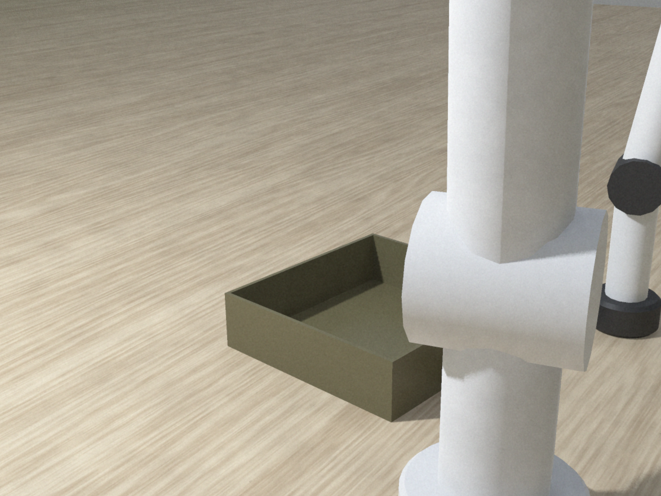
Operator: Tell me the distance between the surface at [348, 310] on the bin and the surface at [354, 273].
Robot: About 2.6 in
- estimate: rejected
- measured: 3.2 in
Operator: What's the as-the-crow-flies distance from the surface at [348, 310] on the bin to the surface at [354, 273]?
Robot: 3.2 in
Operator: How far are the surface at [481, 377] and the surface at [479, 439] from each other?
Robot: About 2.2 in
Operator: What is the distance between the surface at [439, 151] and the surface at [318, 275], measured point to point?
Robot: About 33 in
